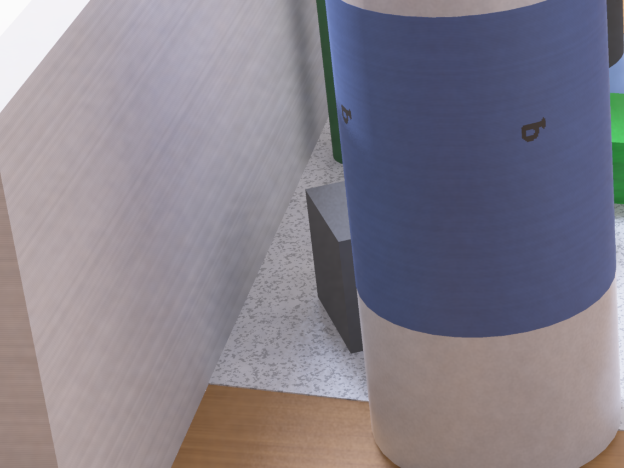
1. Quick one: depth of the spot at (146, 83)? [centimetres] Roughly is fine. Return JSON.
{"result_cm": 45}
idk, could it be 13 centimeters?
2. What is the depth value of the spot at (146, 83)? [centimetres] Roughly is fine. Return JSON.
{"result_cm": 45}
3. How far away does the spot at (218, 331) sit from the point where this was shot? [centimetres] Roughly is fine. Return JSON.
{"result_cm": 51}
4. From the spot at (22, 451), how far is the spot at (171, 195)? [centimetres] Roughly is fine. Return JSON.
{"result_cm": 10}
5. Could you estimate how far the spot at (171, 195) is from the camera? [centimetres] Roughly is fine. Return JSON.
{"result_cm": 47}
